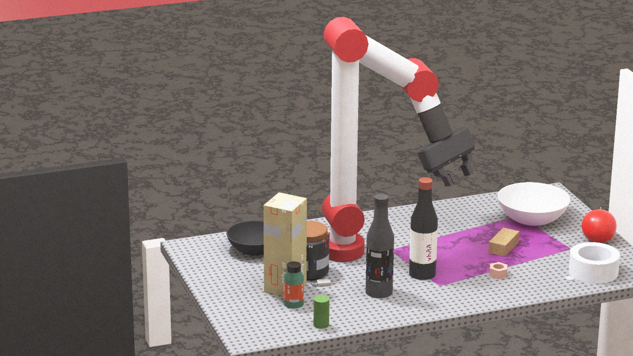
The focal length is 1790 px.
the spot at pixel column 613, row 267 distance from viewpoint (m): 3.99
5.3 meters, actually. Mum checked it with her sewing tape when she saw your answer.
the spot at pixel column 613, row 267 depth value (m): 5.3
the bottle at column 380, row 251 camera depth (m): 5.15
